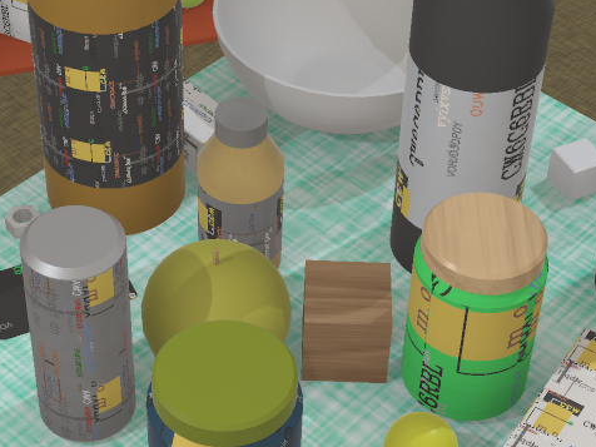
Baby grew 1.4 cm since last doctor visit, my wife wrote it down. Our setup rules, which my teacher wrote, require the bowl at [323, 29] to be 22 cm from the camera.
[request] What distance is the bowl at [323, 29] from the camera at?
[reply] 112.6 cm.
